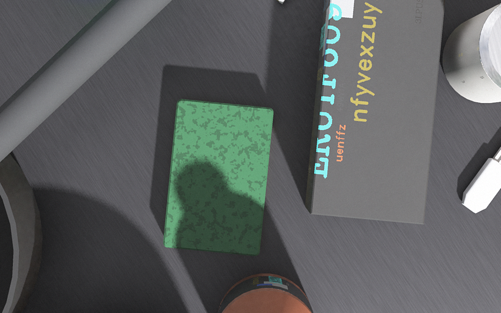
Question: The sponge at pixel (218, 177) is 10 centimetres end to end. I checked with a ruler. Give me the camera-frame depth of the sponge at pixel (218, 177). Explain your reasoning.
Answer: True size = 10.0 cm, as given
Edge pixels: (210, 251), (225, 103)
Size in the image = √((225 − 210)² + (251 − 103)²) = 149 px
Focal length ≈ 1280 px
Distance from the camera = focal length × true size / size in the image = 1280 × 10.0 / 149 = 85.9 cm
